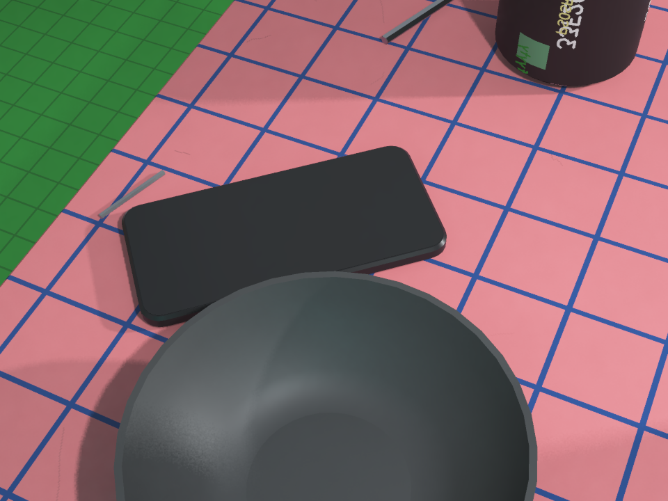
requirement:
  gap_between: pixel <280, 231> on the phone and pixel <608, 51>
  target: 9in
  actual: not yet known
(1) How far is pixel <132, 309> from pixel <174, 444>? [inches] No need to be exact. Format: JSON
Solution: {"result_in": 3}
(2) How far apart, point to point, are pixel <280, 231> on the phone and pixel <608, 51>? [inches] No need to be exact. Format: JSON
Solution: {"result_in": 8}
